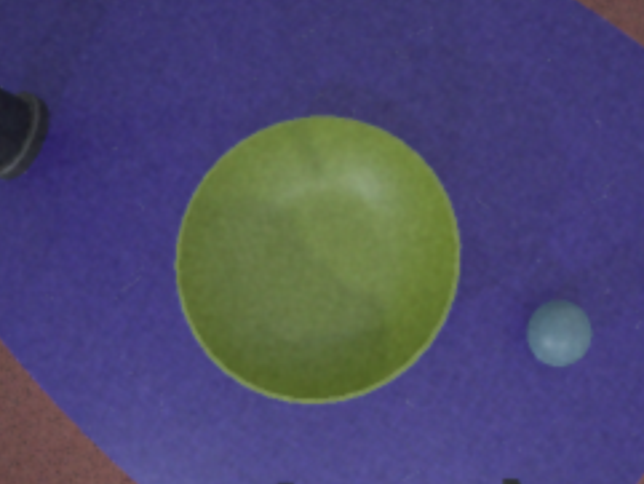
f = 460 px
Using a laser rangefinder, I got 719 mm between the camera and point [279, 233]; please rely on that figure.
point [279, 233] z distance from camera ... 719 mm
